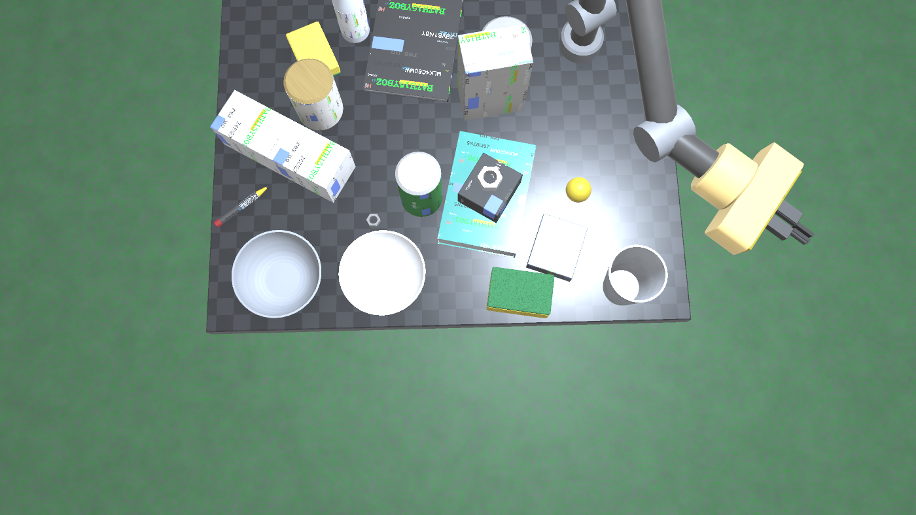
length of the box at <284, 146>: 21.6 cm
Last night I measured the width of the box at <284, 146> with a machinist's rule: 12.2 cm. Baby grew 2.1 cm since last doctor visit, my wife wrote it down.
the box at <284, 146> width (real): 12.2 cm
